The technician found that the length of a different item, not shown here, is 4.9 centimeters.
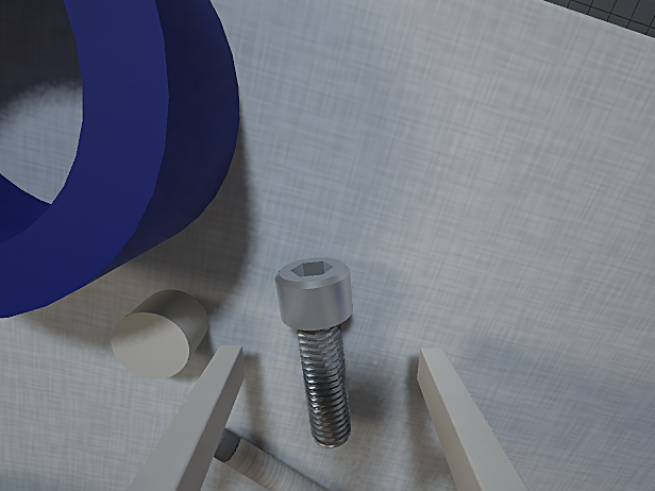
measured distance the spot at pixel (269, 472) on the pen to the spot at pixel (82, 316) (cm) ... 9.9
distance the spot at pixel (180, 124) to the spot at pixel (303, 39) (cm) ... 5.5
